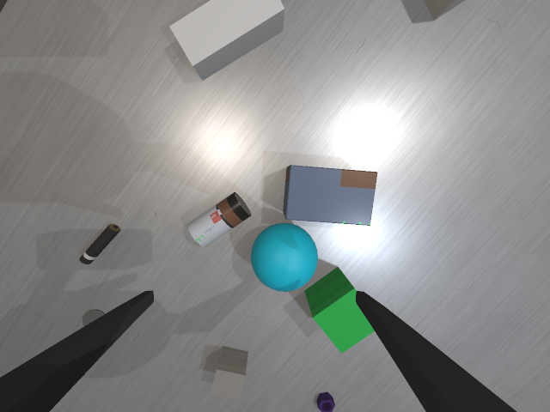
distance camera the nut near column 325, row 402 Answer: about 23.5 cm
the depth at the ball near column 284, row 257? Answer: about 15.4 cm
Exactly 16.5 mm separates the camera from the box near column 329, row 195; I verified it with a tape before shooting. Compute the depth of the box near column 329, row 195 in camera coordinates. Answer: Roughly 16.5 cm. The 16.5 mm figure must have the wrong number or unit.
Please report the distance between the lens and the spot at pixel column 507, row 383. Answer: about 23.8 cm
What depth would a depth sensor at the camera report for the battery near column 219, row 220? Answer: about 17.9 cm
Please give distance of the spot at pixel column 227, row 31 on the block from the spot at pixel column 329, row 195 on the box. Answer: about 14.7 cm
